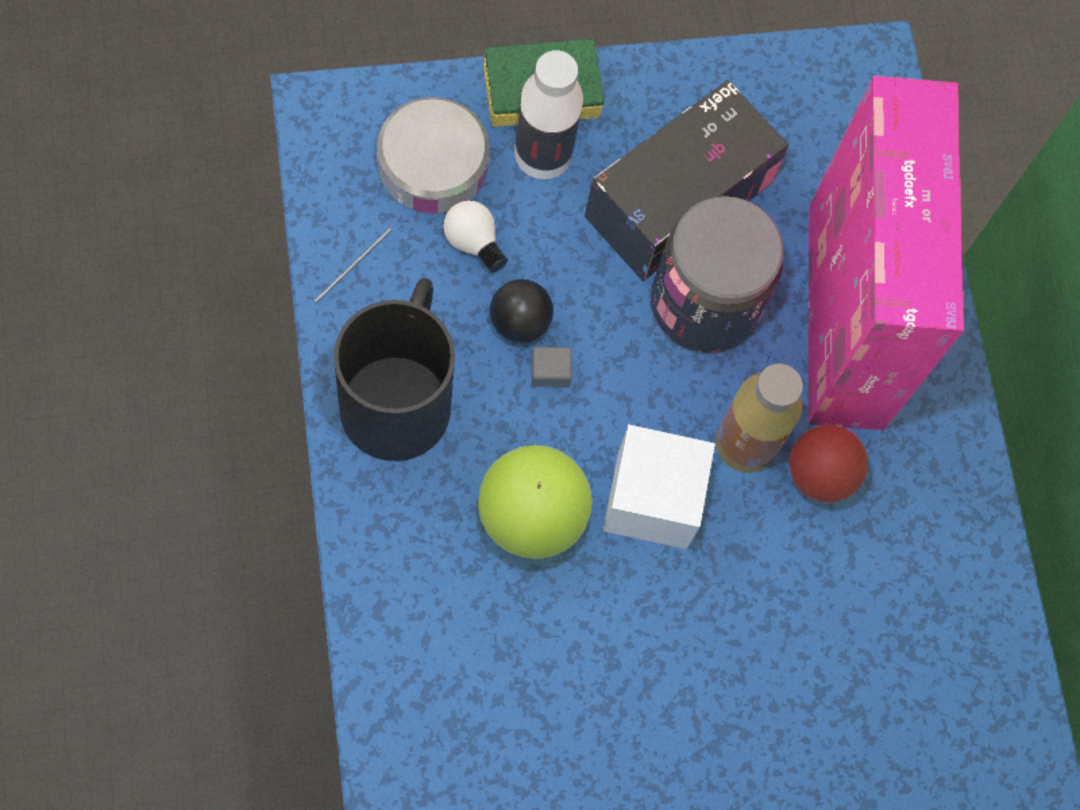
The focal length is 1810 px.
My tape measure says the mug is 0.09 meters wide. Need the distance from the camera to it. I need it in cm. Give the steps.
Physical span = 9.0 cm, as given
Edge pixels: (337, 377), (453, 365)
Span in pixels = √((453 − 337)² + (377 − 365)²) = 117 px
Depth = focal length × physical span / span in pixels = 1810 × 9.0 / 117 = 139.2 cm
